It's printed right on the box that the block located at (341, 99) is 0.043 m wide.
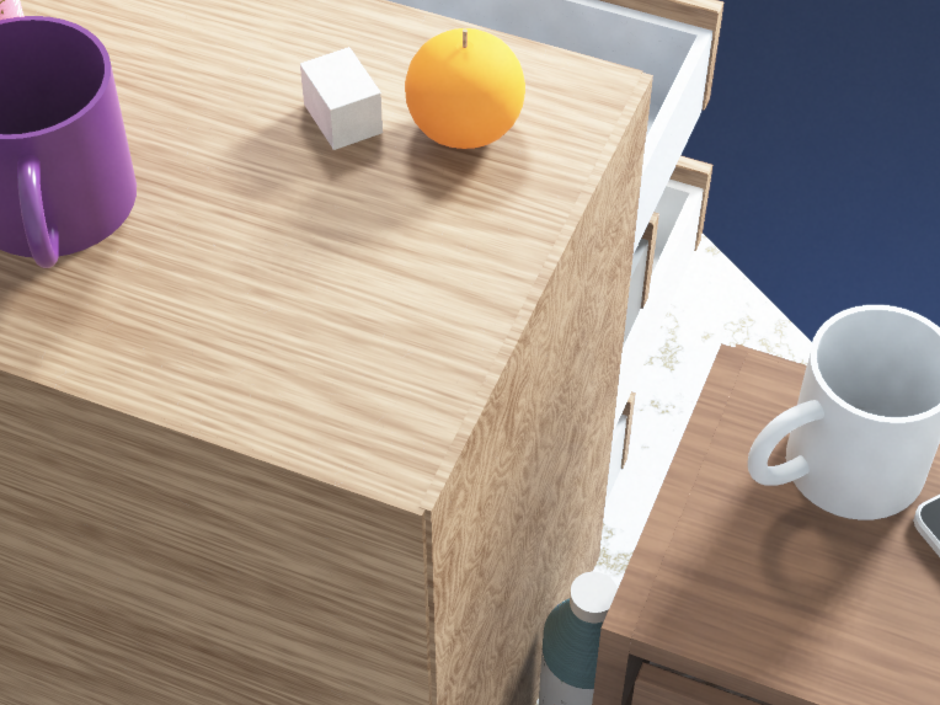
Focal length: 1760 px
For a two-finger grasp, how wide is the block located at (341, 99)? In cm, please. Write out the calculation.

Actual span = 4.3 cm (your figure)
There's nothing to calculate: the width is 4.3 cm.
